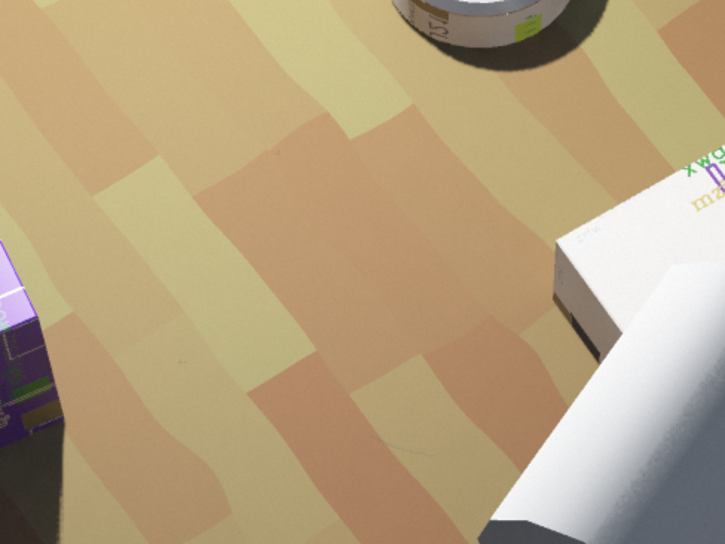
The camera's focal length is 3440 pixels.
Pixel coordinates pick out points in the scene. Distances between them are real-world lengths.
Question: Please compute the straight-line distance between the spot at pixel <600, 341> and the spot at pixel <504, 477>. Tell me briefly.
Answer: It's about 0.068 meters.

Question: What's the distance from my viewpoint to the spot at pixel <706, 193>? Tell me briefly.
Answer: 1.382 meters, roughly.

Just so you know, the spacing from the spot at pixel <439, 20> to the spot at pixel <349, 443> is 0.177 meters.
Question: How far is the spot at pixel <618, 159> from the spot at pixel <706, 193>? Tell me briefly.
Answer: Straight line: 0.072 meters.

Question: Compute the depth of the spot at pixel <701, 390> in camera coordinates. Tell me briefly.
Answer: 0.762 meters from the camera.

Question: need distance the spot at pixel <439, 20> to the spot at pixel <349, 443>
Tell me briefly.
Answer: Using the given value, 0.177 meters.

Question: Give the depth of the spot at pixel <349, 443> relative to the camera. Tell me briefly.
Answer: The camera is 1.292 meters from the spot at pixel <349, 443>.

